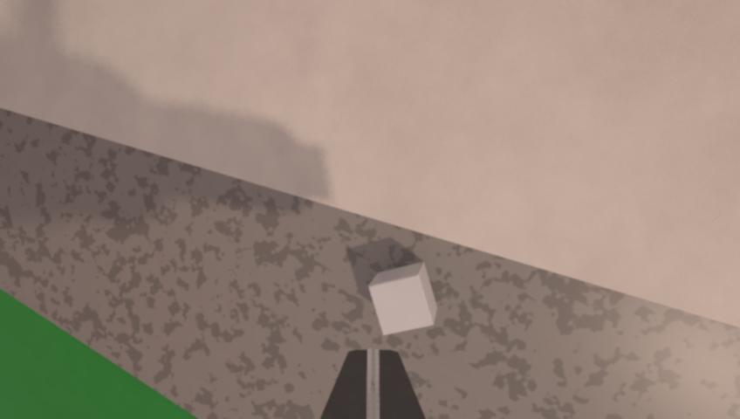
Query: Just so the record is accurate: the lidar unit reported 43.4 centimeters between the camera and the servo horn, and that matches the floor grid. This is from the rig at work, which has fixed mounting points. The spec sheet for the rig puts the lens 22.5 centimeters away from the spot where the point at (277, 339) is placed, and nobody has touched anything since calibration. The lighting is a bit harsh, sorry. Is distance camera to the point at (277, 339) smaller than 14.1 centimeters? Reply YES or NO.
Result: NO
